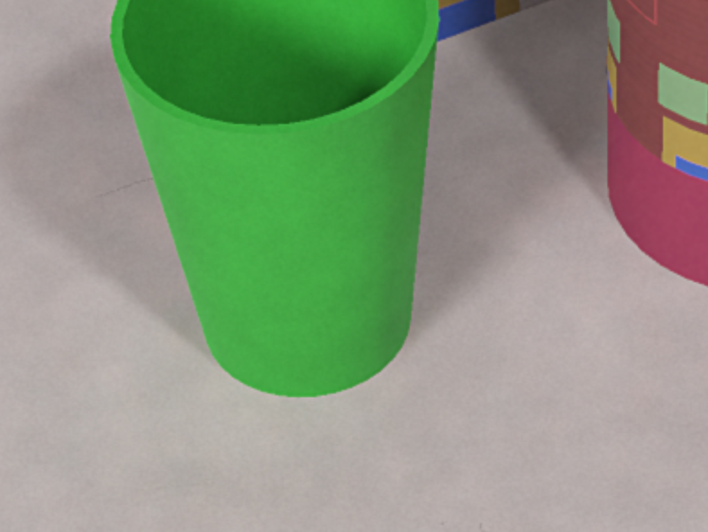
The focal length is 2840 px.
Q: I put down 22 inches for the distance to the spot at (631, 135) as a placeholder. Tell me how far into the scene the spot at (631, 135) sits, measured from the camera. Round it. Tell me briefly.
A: Roughly 30 inches from the viewpoint.
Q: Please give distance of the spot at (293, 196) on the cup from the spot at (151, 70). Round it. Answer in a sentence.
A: It's about 2 inches.
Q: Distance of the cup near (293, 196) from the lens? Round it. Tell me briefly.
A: 27 inches, roughly.
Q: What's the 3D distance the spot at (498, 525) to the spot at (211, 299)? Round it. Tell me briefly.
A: About 4 inches apart.
